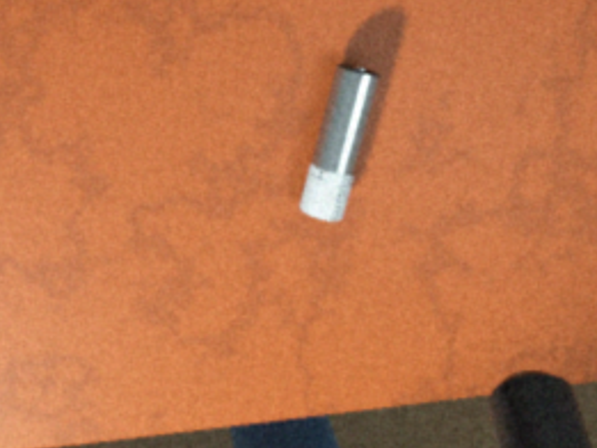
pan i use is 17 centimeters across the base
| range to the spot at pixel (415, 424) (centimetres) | 107 |
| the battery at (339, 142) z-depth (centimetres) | 39 |
